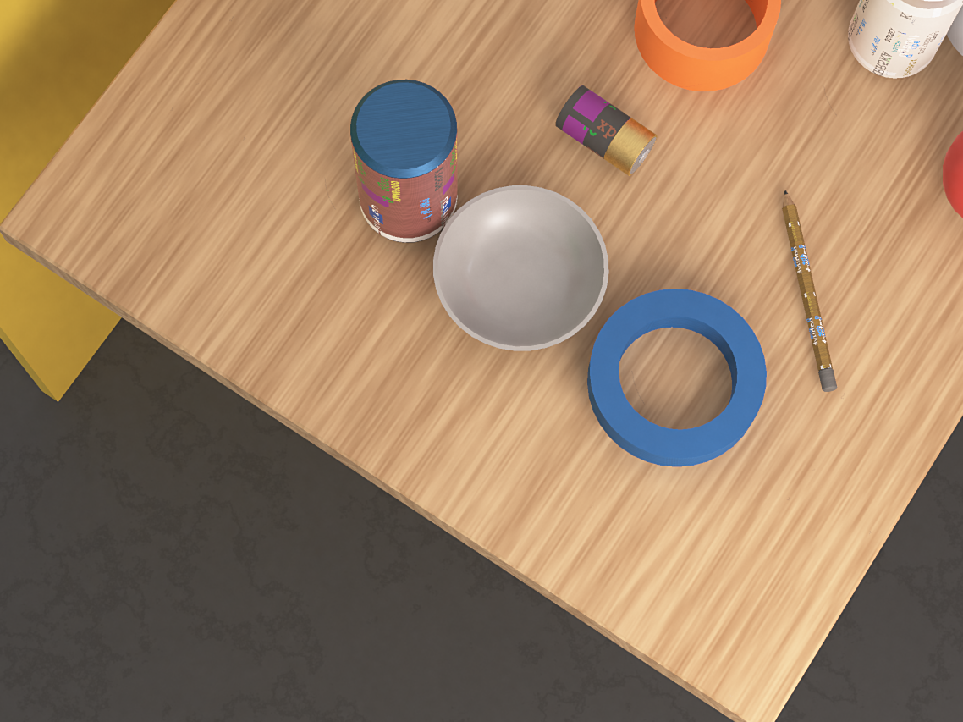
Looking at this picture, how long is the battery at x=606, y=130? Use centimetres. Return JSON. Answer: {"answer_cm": 6.5}
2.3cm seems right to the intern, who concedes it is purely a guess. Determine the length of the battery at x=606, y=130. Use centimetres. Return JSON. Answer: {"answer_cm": 6.5}
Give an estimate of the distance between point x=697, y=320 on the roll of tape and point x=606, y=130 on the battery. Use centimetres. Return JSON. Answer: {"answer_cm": 14.2}
